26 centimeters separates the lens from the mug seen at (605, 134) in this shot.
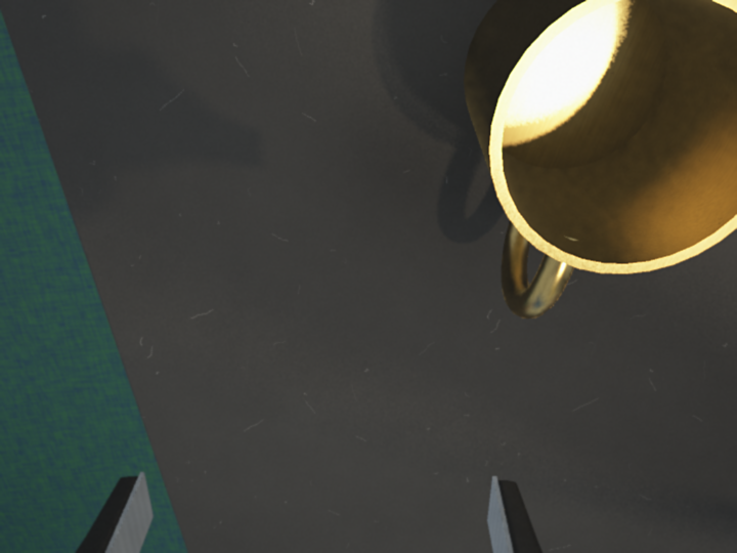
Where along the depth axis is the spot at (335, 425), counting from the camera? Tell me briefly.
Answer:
The camera is 33.8 centimeters from the spot at (335, 425).
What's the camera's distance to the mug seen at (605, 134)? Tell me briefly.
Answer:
26 centimeters.
